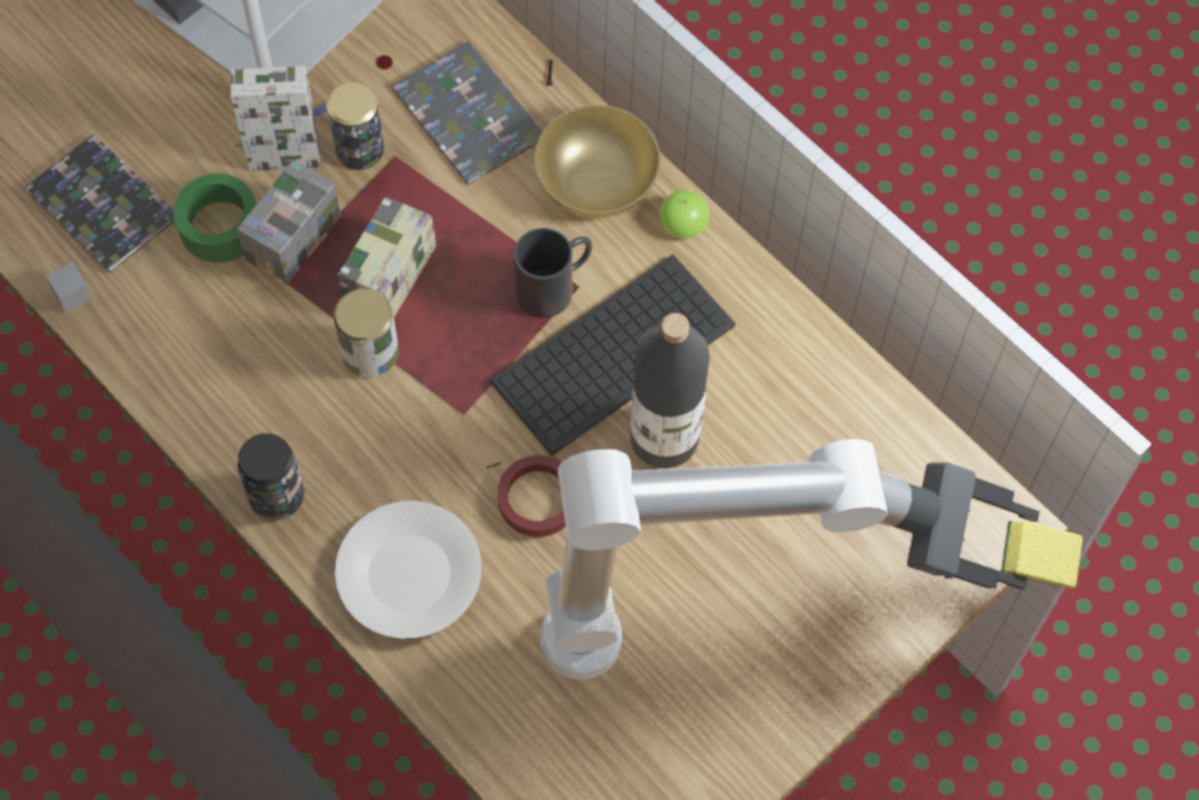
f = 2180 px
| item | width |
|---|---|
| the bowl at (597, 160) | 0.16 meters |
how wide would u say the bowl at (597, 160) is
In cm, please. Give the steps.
Real size = 16.0 cm (from the question)
No estimate is needed, so the answer is 16.0 cm.
